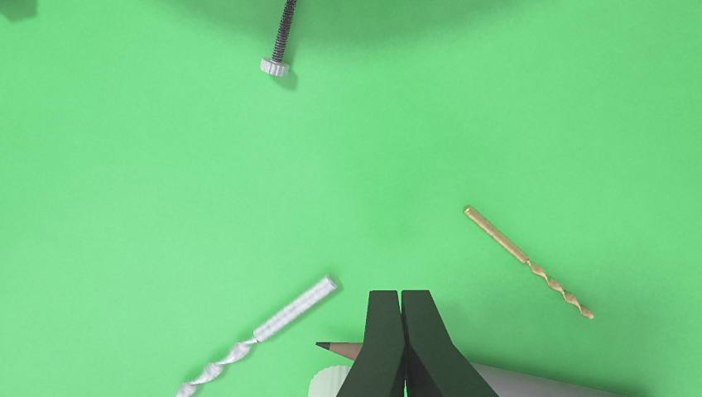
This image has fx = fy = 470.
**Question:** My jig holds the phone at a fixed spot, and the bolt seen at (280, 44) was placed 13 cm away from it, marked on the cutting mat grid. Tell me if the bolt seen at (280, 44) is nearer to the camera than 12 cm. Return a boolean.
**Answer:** false

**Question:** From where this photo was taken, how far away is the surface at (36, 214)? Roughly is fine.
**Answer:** ~16 cm

